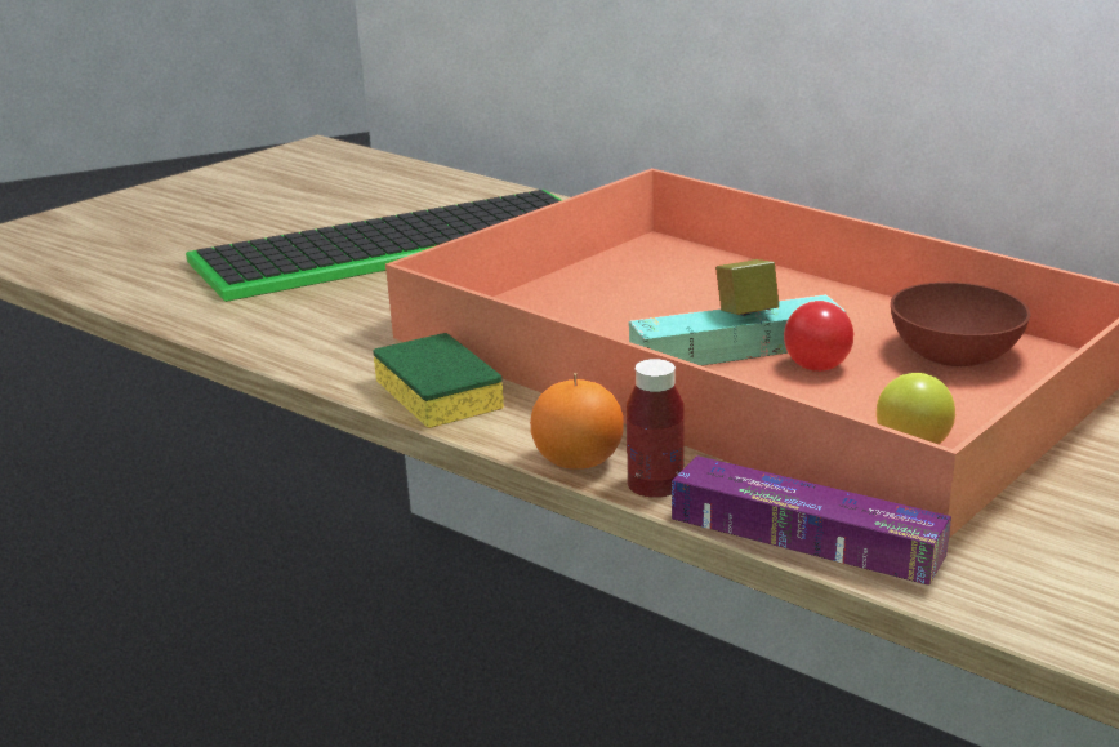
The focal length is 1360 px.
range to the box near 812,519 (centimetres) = 98.3
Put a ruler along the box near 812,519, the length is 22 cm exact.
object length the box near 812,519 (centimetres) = 22
